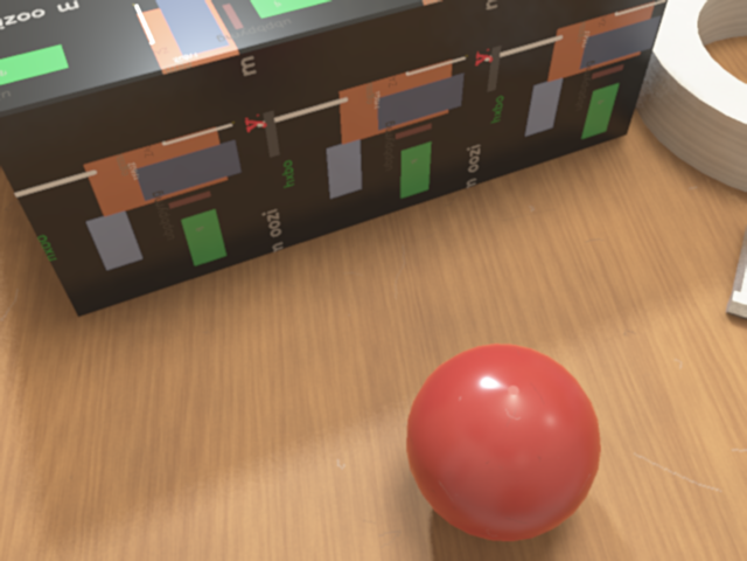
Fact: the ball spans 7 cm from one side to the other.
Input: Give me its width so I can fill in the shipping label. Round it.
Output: 7 cm.
